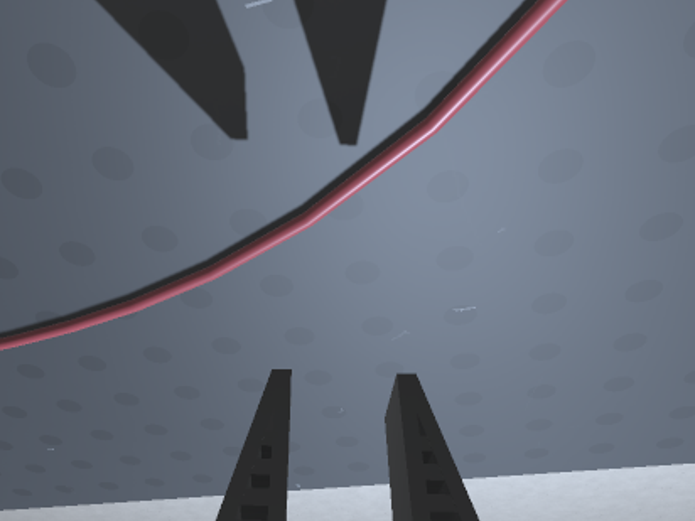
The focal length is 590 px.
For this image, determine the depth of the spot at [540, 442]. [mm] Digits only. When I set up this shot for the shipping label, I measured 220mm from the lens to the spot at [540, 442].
220
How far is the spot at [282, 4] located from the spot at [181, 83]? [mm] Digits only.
25
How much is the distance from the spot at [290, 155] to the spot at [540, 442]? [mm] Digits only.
155
